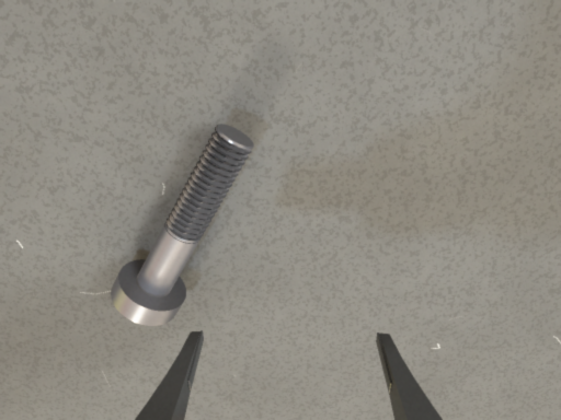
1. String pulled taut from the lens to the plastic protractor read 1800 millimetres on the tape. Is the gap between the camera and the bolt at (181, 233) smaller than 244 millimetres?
Yes.
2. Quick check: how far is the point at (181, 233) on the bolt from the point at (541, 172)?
191 millimetres.
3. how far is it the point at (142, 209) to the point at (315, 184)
94 millimetres.
